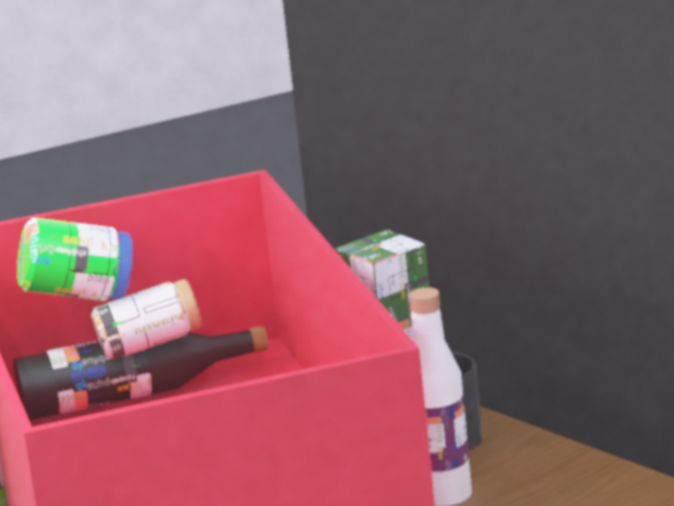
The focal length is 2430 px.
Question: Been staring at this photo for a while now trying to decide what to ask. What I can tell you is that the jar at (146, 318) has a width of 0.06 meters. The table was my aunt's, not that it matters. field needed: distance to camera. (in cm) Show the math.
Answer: Physical size = 6.0 cm (given)
Endpoints: (137, 292), (155, 344)
Size in the image = √((155 − 137)² + (344 − 292)²) = 55 px
Depth = focal length × physical size / size in the image = 2430 × 6.0 / 55 = 265.1 cm
